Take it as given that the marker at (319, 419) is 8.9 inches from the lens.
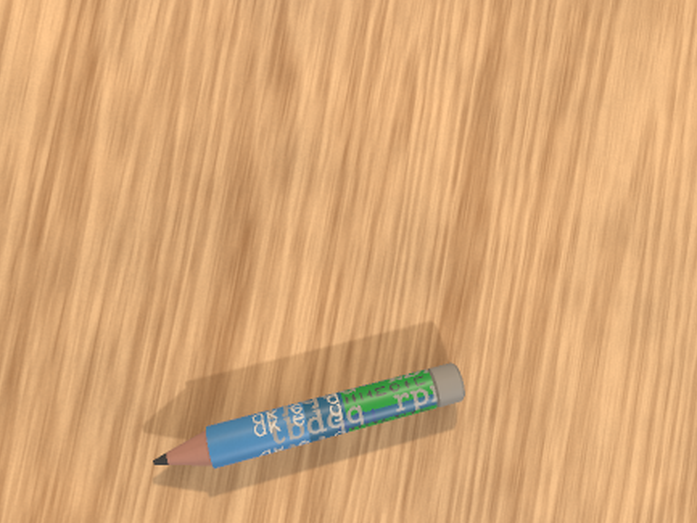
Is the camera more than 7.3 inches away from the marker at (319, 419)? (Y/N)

Y.

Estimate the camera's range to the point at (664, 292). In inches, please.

About 10.1 inches.

